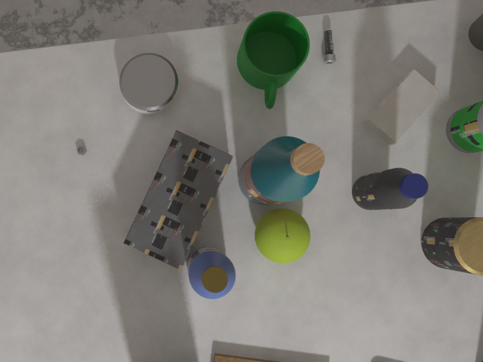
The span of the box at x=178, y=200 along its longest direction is 170 millimeters.
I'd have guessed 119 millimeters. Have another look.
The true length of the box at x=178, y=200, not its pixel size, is 170 millimeters.
